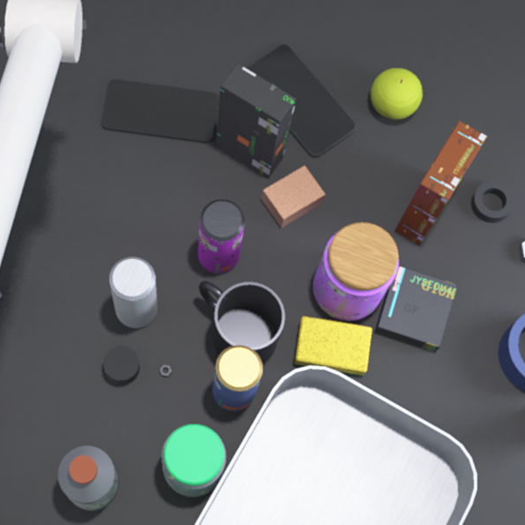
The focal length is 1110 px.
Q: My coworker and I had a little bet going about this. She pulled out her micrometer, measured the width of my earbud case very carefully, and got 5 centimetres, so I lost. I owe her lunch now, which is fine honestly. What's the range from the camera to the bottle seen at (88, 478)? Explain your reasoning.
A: Physical span ~ 6.1 cm
Opposite edges: (69, 498), (108, 458)
Span in the image = sqrt((108 - 69)**2 + (498 - 458)**2) = 56 px
Depth = focal length * physical span / span in the image = 1110 * 6.1 / 56 = 120.9 cm
